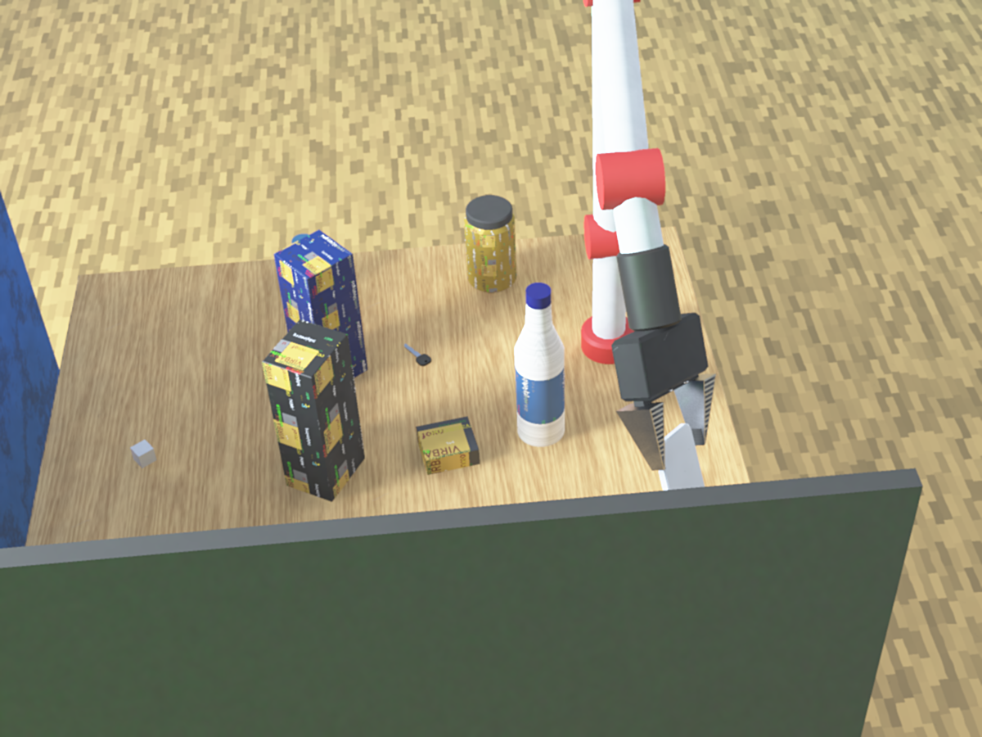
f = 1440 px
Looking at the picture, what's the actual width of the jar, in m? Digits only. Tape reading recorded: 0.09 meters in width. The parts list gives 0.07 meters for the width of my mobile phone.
0.09
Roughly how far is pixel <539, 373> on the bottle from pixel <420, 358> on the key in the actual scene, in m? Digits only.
0.35
